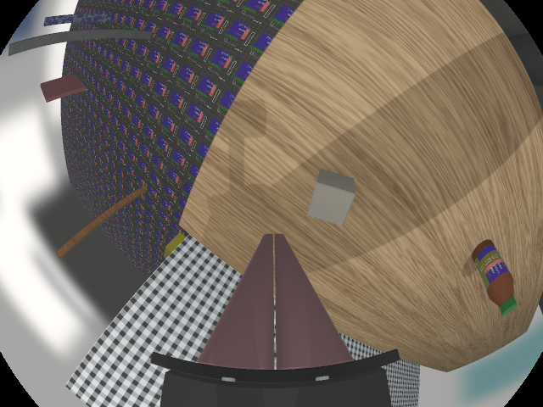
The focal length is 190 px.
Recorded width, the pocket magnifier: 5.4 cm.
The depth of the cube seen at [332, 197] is 19.4 cm.
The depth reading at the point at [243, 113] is 22 cm.
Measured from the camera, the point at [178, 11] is 74.5 cm away.
